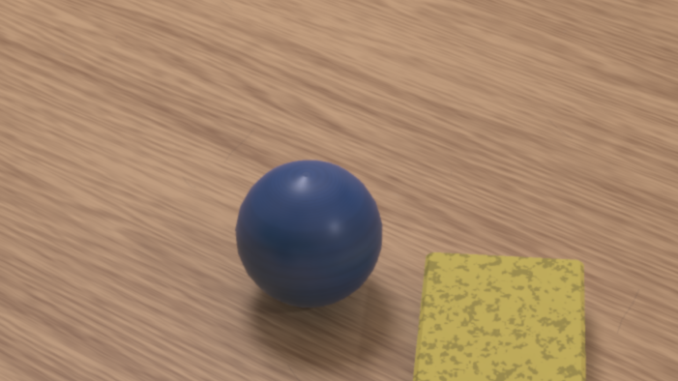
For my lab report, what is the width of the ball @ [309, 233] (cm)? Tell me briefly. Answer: My estimate is 6.5 centimeters.
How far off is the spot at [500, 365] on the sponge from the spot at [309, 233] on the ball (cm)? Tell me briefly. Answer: About 10.1 centimeters.
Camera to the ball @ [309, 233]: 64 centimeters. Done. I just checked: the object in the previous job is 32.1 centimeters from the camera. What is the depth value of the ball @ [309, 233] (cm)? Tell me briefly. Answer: From what you told me, 64 centimeters.
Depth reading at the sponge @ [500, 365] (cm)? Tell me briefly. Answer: That's 62.3 centimeters.
